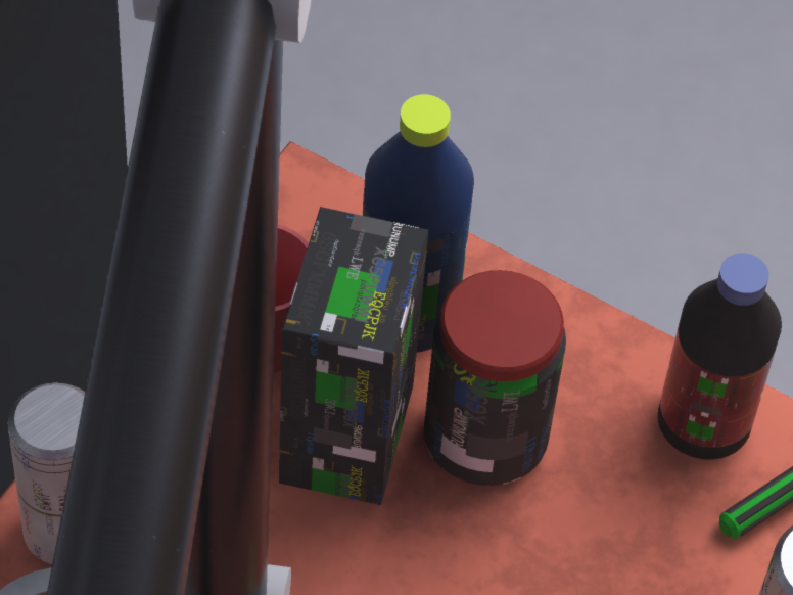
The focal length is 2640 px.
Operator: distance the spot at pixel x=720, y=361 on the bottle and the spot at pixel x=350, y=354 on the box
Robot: Roughly 0.24 m in a straight line.
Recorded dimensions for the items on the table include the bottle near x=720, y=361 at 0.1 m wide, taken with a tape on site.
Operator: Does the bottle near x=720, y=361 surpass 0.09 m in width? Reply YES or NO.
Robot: YES.
